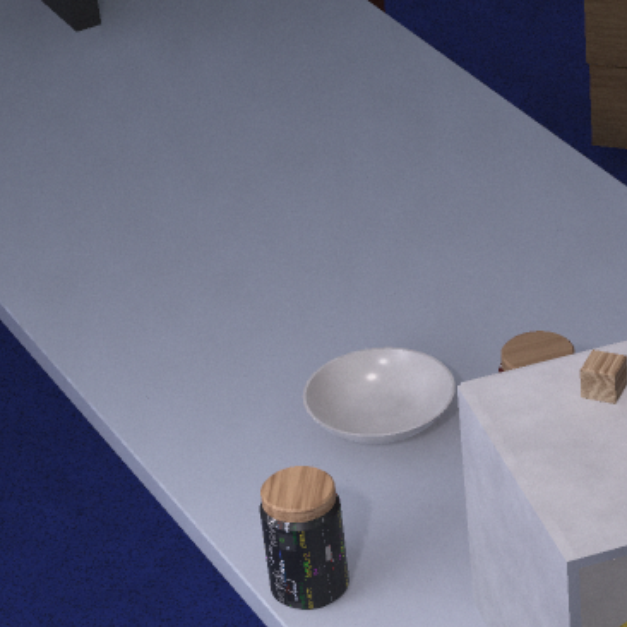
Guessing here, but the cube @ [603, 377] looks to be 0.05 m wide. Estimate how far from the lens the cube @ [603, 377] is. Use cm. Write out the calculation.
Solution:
Physical size ≈ 3.6 cm
Endpoints: (582, 373), (626, 380)
Size in the image = √((626 − 582)² + (380 − 373)²) = 45 px
Focal length ≈ 2420 px
Depth = focal length × physical size ÷ size in the image = 2420 × 3.6 ÷ 45 = 193.6 cm
